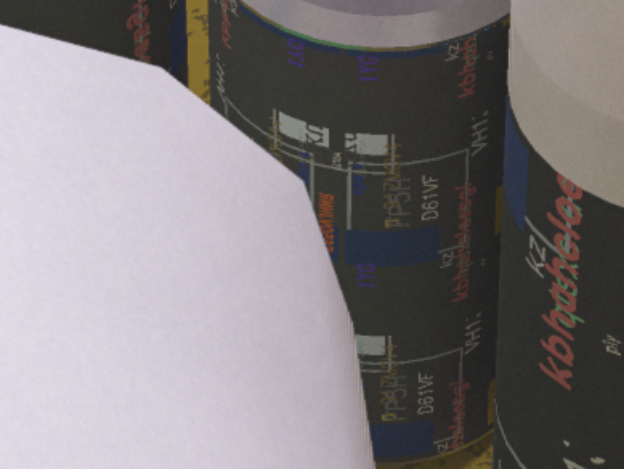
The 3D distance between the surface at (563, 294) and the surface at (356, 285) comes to 64 millimetres.
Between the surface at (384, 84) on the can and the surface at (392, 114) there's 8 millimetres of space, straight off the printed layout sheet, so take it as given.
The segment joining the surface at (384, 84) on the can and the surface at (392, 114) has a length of 8 millimetres.
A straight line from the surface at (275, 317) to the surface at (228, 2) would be 431 millimetres long.
